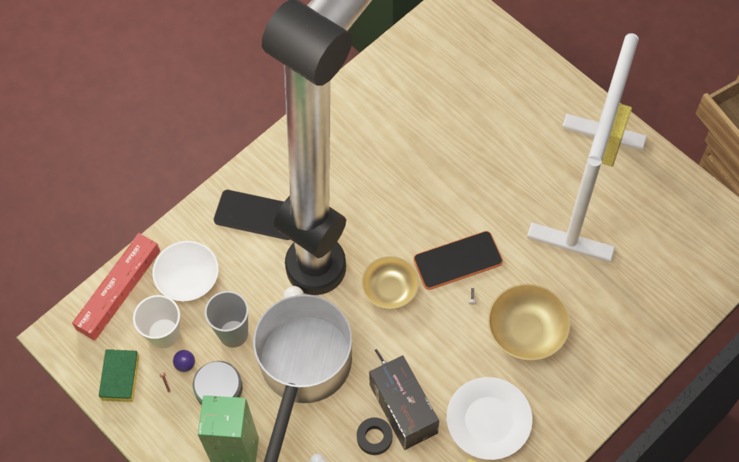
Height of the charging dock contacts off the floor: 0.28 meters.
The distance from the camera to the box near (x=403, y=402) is 2.16 meters.
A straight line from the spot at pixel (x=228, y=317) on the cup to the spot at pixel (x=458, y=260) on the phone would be 0.43 meters long.
